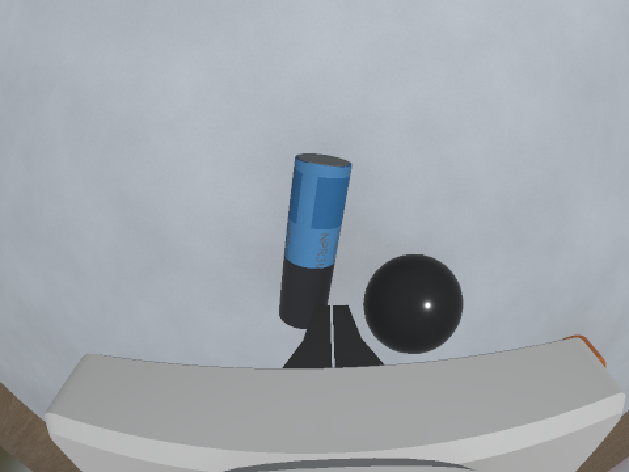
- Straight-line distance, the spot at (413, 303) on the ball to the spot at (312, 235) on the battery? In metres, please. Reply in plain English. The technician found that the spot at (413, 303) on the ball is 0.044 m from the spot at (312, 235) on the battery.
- Straight-line distance, the spot at (413, 303) on the ball to the spot at (312, 235) on the battery: 0.044 m.
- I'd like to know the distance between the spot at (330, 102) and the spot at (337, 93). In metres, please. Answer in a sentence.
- The 3D distance between the spot at (330, 102) and the spot at (337, 93) comes to 0.004 m.
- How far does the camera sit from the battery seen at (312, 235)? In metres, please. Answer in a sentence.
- The battery seen at (312, 235) has a depth from the camera of 0.122 m.
